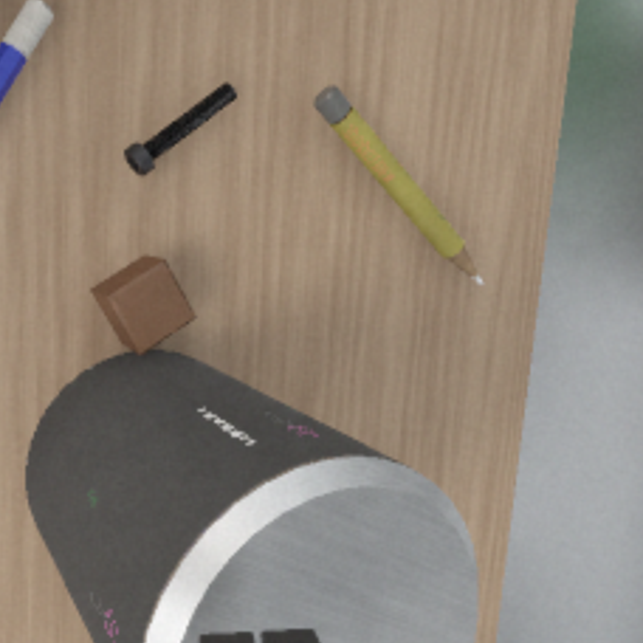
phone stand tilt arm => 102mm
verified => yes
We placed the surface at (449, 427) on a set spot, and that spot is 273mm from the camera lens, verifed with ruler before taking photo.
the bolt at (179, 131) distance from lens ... 192mm
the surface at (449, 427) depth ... 273mm
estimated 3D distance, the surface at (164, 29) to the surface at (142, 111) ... 22mm
